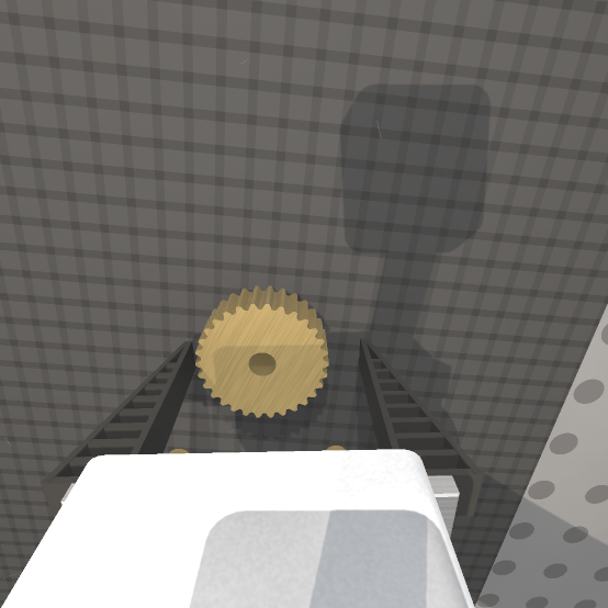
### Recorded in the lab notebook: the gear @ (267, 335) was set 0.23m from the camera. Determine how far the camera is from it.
0.23m

